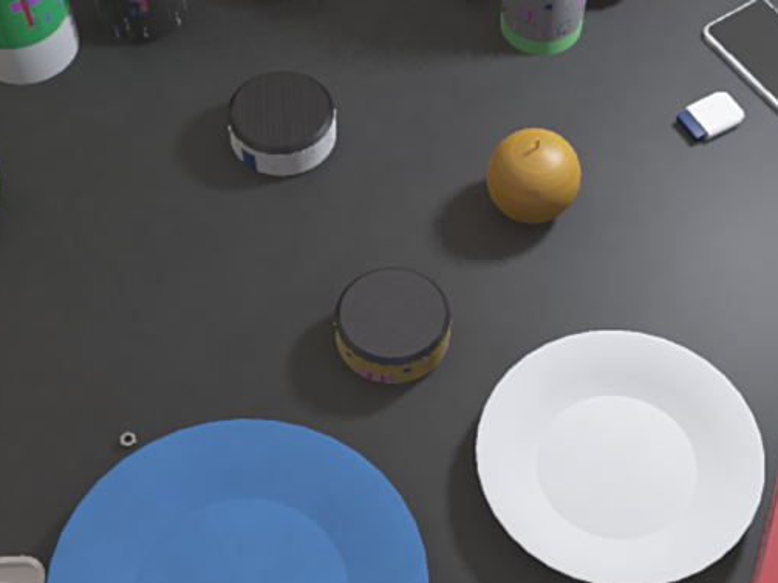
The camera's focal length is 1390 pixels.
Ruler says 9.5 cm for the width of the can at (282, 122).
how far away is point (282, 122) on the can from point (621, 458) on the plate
approx. 43.5 cm
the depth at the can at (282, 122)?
approx. 125.4 cm
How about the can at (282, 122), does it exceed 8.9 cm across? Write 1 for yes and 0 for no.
1
